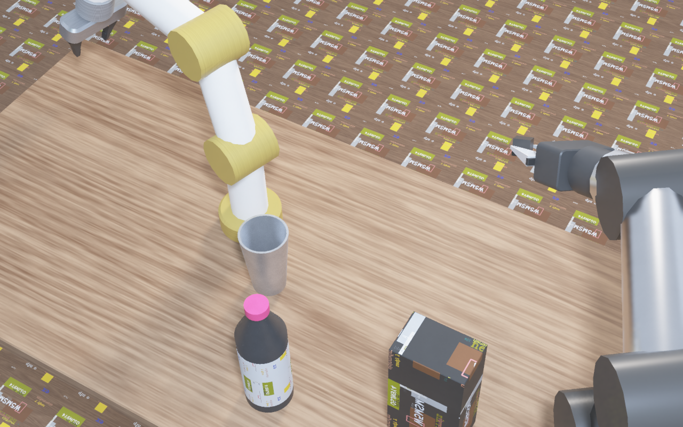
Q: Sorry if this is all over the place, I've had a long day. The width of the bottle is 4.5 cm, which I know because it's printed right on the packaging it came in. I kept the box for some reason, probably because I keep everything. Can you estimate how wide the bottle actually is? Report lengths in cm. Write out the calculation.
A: Actual span ≈ 4.5 cm, as given
Answer: 4.5 cm
